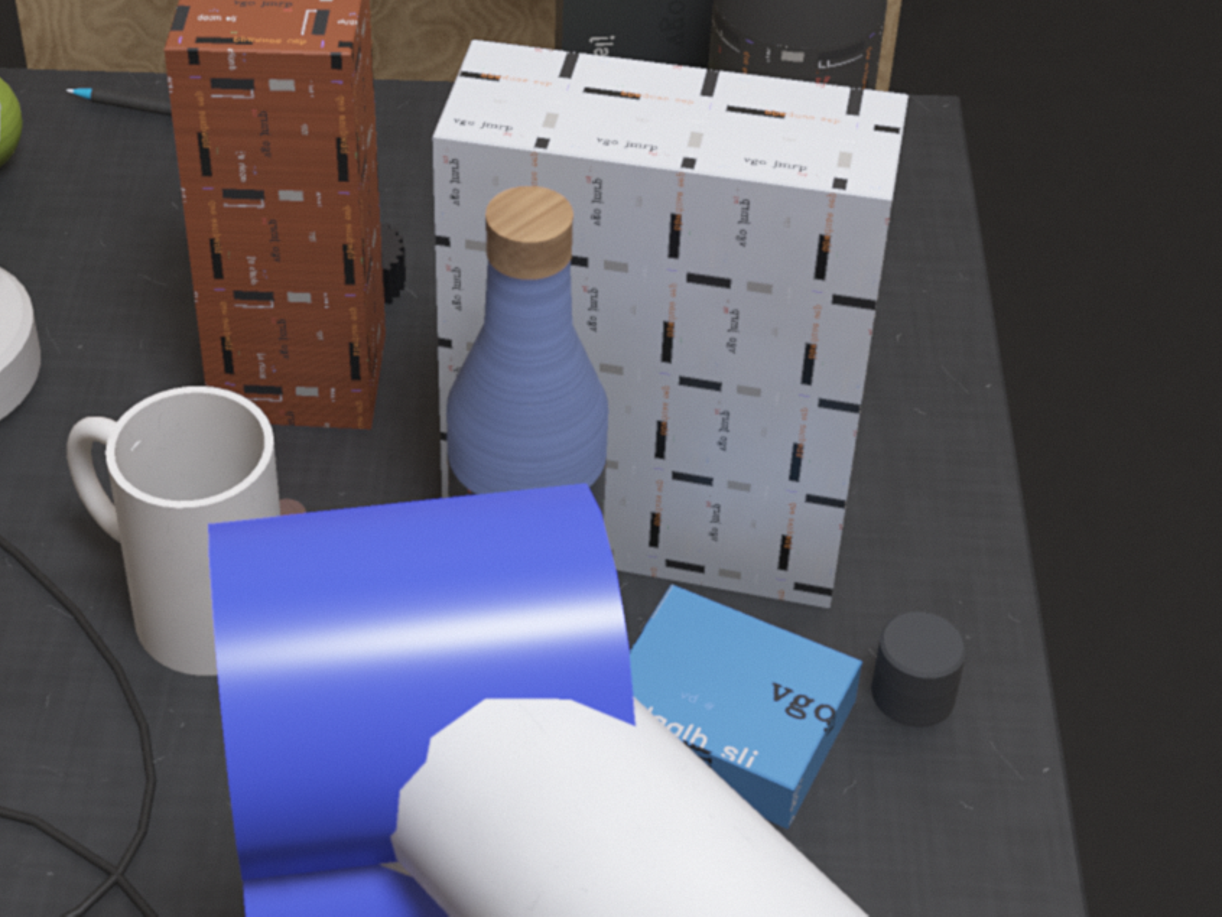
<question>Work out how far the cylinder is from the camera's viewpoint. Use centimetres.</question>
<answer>84.9 centimeters or so.</answer>
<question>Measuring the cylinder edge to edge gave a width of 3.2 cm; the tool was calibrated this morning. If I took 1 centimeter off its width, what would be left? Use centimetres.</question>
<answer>That comes to 2.2 centimeters.</answer>
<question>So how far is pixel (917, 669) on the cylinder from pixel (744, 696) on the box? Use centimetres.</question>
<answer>6.7 centimeters</answer>
